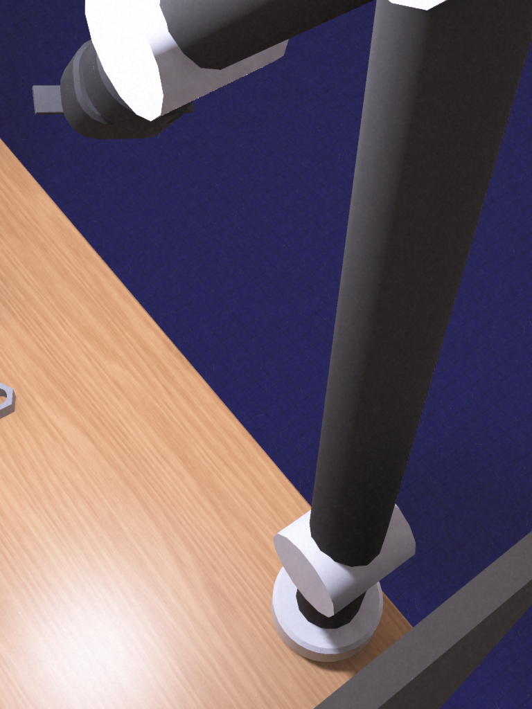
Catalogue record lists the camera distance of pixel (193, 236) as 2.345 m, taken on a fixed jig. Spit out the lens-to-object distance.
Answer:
2.345 m
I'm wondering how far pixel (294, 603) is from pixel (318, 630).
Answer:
0.033 m
